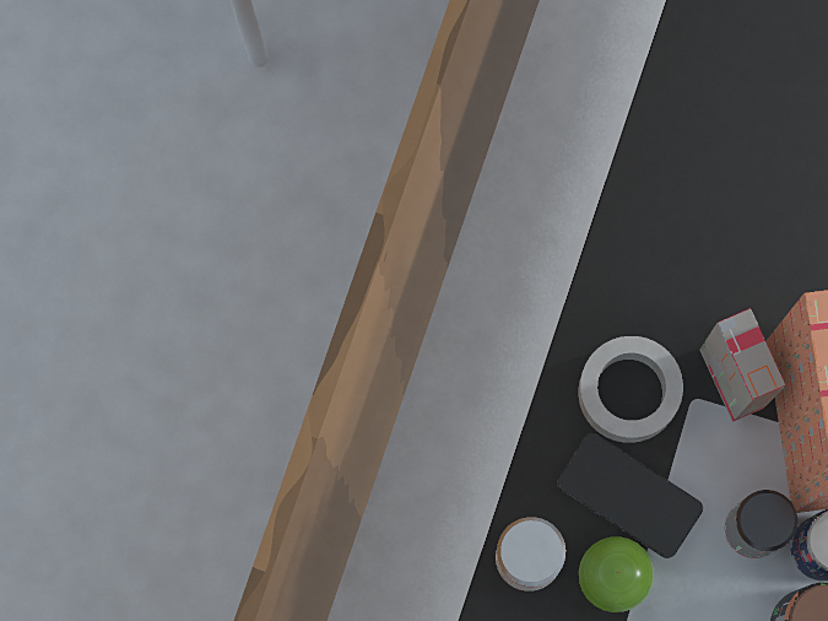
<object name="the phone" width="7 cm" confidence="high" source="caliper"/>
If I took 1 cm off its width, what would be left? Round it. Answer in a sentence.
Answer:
That would be 6 cm.
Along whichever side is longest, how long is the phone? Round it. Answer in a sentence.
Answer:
It's 15 cm long.
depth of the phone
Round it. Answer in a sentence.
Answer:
The depth is 247 cm.
